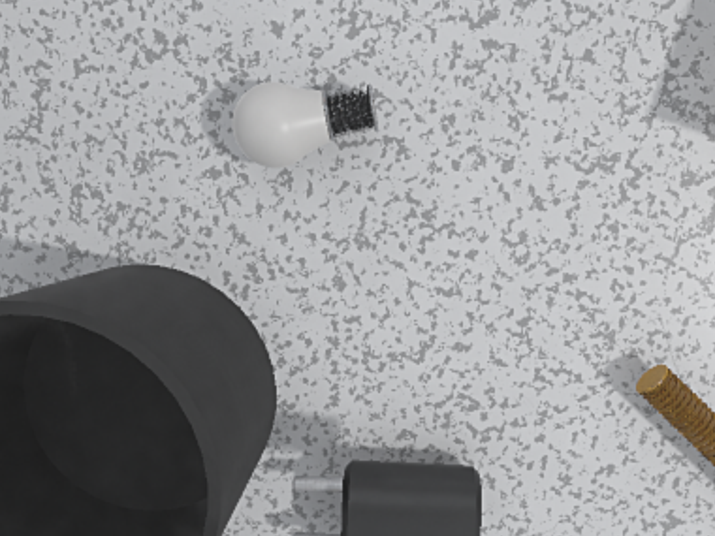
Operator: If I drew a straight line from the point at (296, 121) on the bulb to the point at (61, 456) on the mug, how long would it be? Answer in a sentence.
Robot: I'd say 13.3 cm.
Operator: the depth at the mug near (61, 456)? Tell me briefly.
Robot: Roughly 23.3 cm from the viewpoint.
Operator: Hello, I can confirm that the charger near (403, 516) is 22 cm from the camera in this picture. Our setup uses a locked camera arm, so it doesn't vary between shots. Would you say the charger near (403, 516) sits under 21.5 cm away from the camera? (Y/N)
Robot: N
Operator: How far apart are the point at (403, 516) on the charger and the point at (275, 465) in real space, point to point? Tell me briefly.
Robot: 5.2 cm
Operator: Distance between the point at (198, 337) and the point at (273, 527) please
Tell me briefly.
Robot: 9.5 cm
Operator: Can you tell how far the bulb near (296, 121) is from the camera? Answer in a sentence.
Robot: It's 21.3 cm away.
